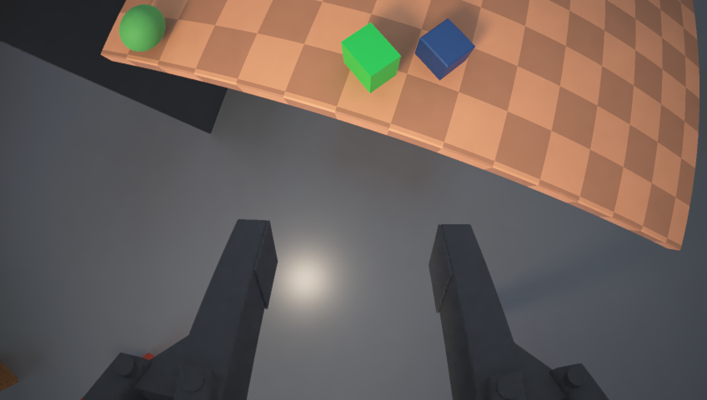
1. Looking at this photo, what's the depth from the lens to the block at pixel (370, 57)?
~11.4 inches
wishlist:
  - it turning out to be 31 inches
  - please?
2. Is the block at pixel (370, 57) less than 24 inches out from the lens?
yes
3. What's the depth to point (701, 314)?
~48 inches
